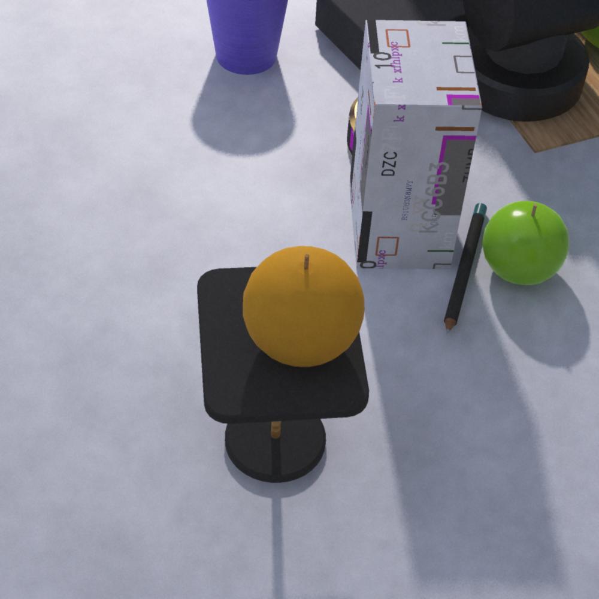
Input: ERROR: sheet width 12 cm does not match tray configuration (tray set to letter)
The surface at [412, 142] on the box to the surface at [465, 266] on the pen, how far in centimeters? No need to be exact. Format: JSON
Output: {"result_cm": 13}
